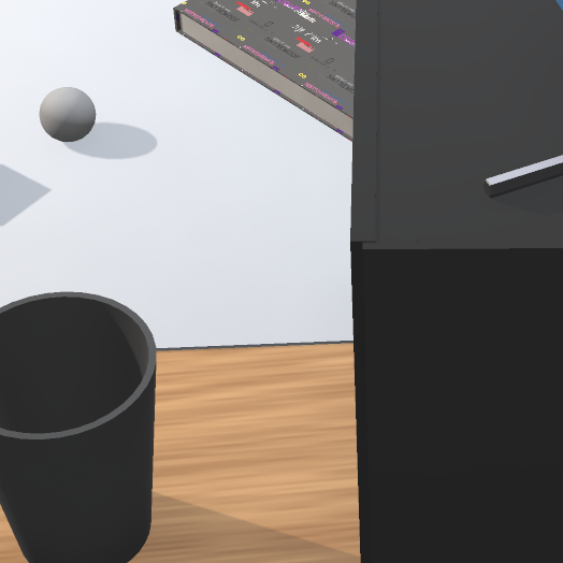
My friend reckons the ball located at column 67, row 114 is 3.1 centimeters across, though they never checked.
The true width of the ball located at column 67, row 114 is 2.9 centimeters.
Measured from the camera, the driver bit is 60.7 centimeters away.
